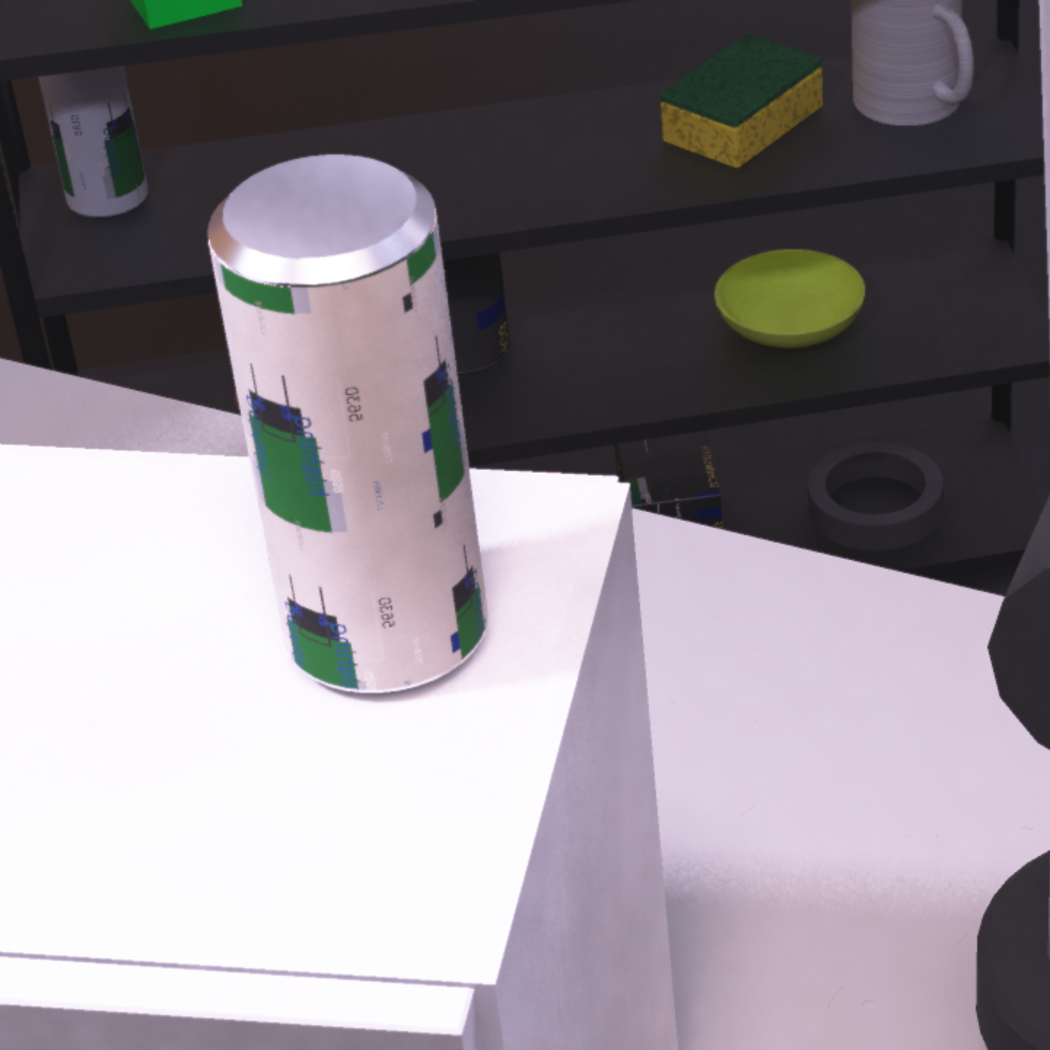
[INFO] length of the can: 13.9cm
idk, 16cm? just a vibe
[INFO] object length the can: 13.9cm
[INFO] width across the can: 5.2cm
